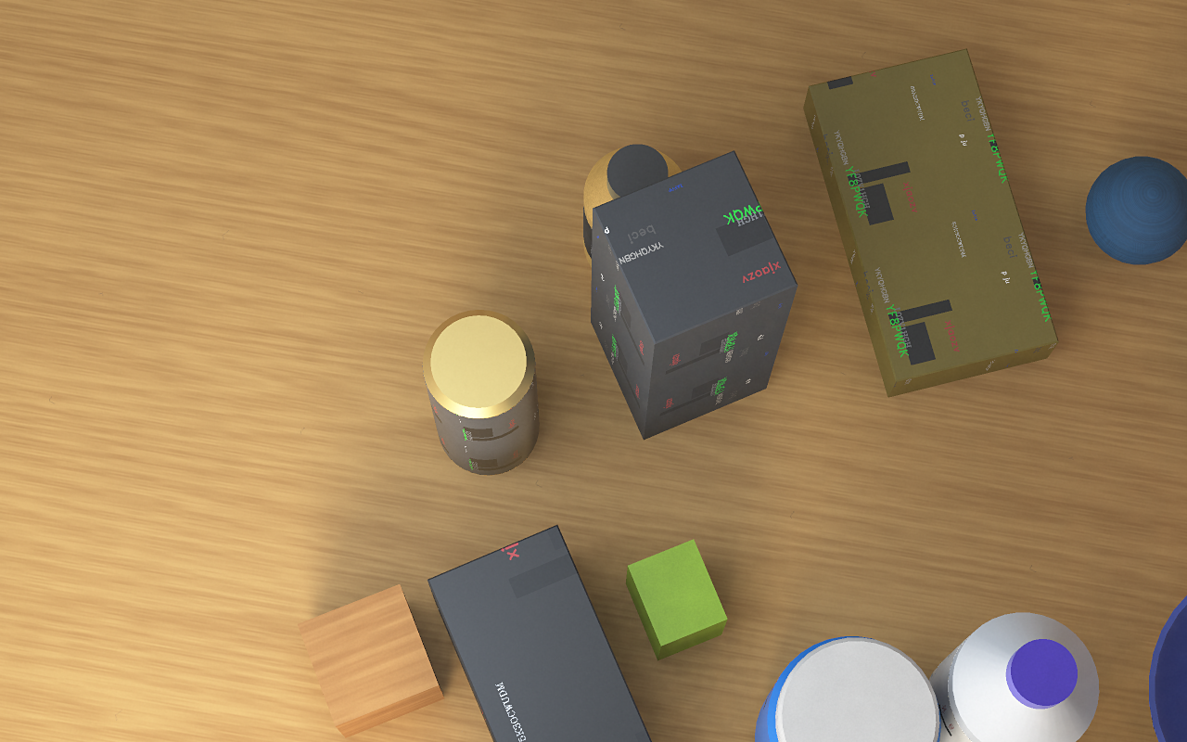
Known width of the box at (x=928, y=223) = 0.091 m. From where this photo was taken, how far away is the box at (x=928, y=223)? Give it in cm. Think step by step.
Real span: about 9.1 cm (as stated)
Edge pixels: (844, 246), (1012, 197)
Span in pixels = sqrt((1012 - 844)^2 + (246 - 197)^2) = 175 px
Focal length: about 2410 px
Distance from the camera = focal length * real span / span in pixels = 2410 * 9.1 / 175 = 125.3 cm
